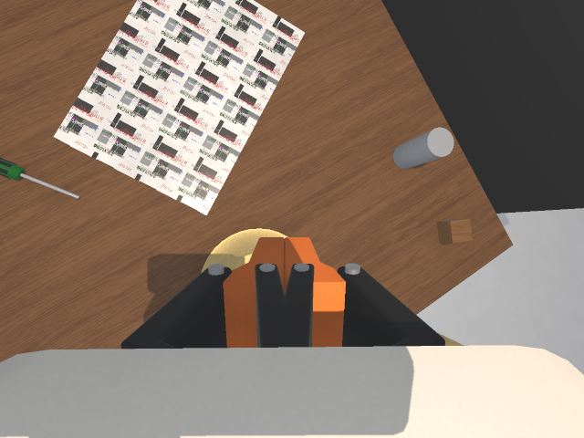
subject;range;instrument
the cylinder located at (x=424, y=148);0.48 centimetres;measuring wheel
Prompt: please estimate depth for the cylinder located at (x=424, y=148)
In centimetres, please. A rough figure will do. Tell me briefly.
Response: About 45 centimetres, going by the photo. Is 0.48 centimetres a typo?

